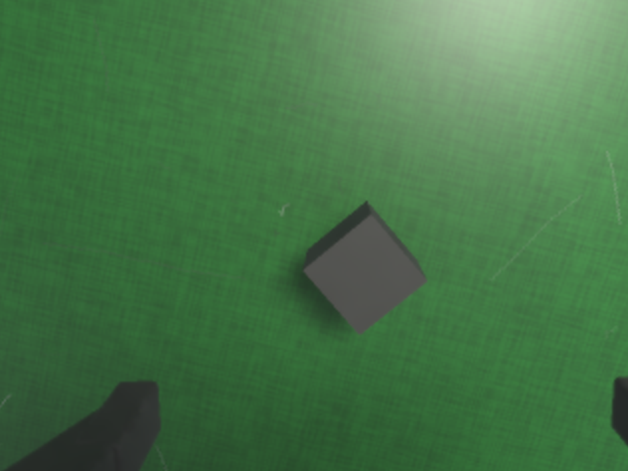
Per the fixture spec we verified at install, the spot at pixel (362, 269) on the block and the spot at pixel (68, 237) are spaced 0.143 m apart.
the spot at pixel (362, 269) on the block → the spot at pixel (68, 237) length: 0.143 m
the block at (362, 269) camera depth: 0.259 m
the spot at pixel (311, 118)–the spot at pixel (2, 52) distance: 0.143 m
